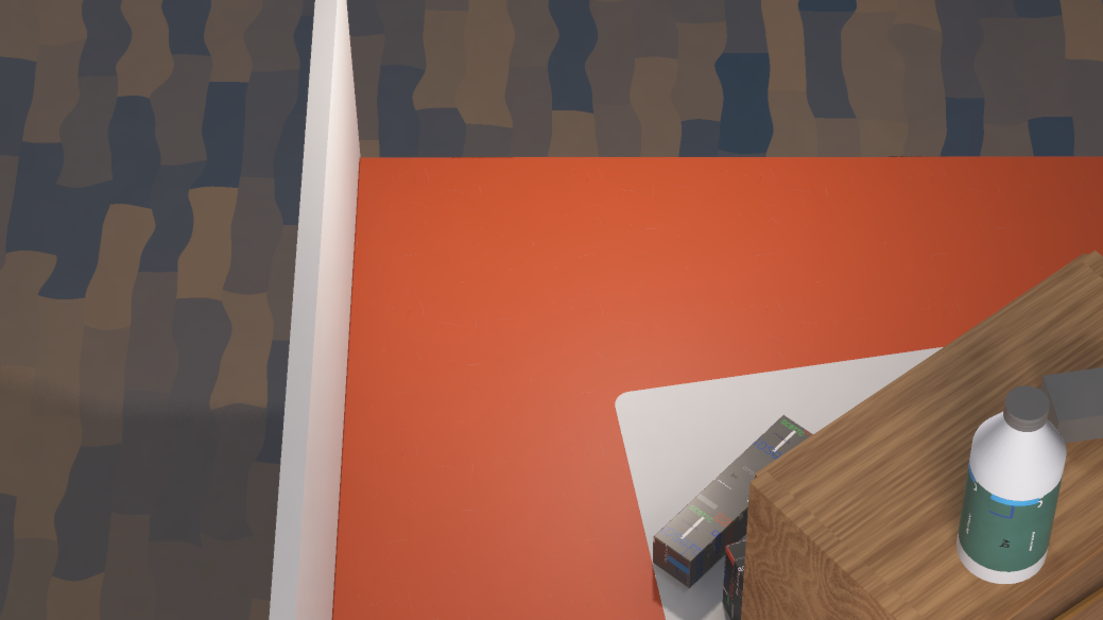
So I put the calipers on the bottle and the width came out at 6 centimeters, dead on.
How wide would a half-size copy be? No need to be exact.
That comes to 3 centimeters.
